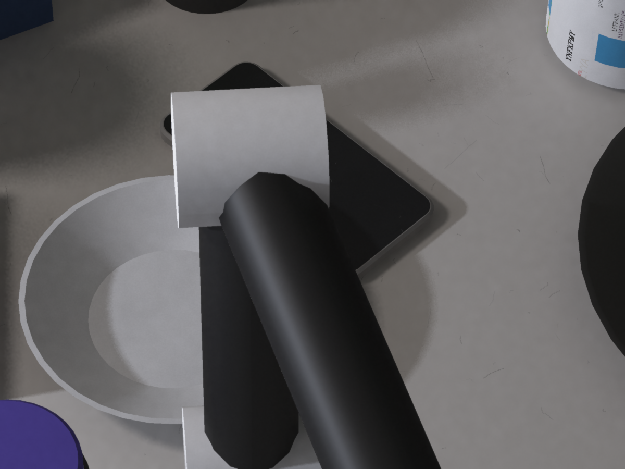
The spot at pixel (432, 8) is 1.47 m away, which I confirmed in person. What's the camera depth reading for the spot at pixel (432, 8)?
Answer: 1.47 m
